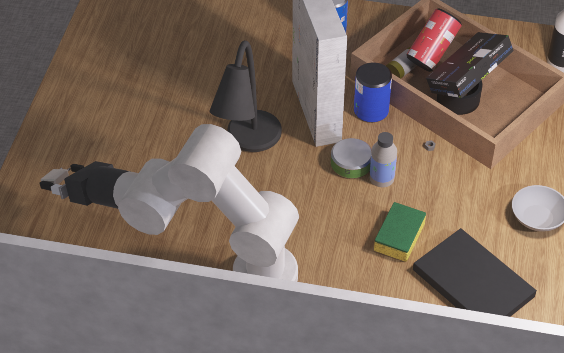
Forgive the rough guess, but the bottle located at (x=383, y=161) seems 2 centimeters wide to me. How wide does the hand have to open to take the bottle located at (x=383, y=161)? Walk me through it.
Depth ≈ 237.9 cm
Edges: (371, 158), (396, 160)
Size in the image = √((396 - 371)² + (160 - 158)²) = 25 px
Focal length ≈ 1210 px
Actual size = depth · size in the image / focal length = 237.9 · 25 / 1210 = 4.9 cm
